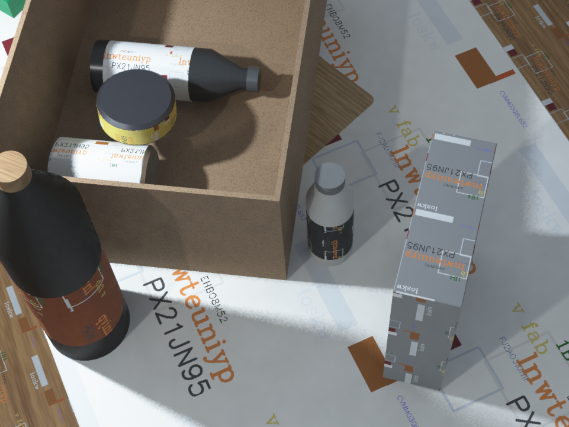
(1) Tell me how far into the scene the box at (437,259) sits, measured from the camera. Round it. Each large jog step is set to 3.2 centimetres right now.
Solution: Depth: 89 centimetres.
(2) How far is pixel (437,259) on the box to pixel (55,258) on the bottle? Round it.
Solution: approx 33 centimetres
